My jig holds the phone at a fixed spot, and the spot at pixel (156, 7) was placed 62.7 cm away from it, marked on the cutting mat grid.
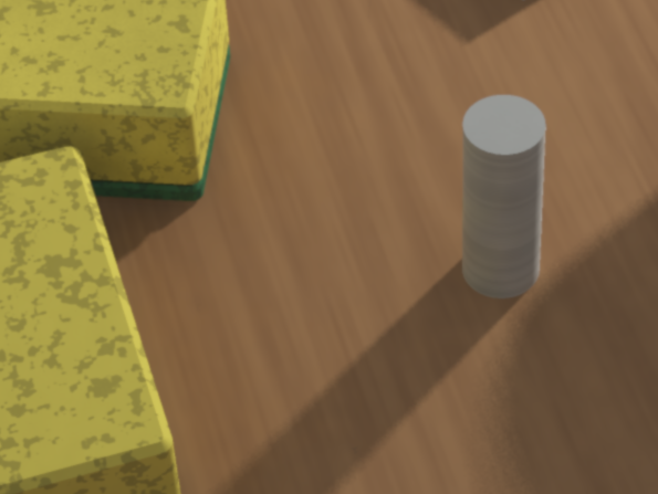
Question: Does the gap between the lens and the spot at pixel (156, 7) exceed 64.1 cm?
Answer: nope

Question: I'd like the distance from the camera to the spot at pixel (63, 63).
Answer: 61.4 cm

